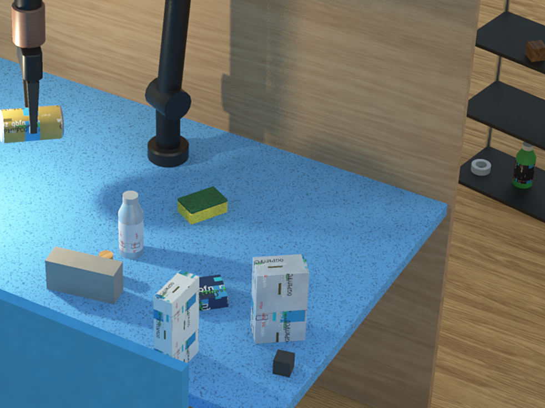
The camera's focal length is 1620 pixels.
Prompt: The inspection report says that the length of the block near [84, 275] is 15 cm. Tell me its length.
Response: Along its longest axis, the block near [84, 275] measures 15 cm.

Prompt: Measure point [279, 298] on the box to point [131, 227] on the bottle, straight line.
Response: Measured point to point, point [279, 298] on the box and point [131, 227] on the bottle are 37 cm apart.

